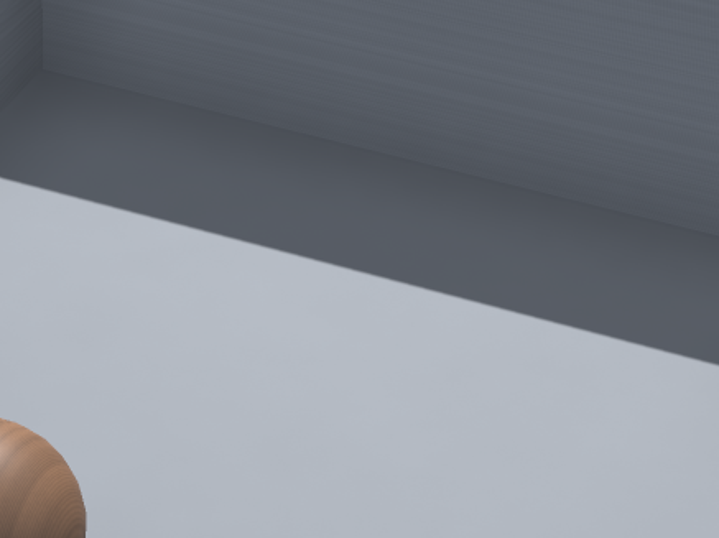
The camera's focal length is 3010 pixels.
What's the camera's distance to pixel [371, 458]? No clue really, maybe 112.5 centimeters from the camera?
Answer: Maybe 84.8 centimeters.
